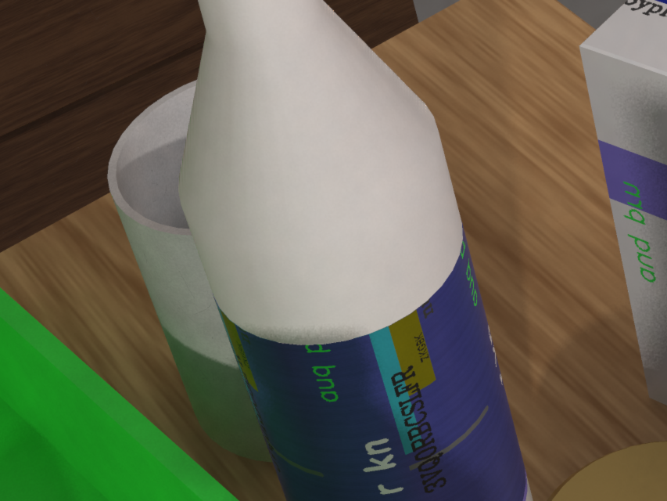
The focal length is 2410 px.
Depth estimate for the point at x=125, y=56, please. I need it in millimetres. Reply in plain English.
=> Roughly 1721mm.
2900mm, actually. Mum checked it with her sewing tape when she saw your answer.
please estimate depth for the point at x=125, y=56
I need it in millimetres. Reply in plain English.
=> It's 2900mm away.
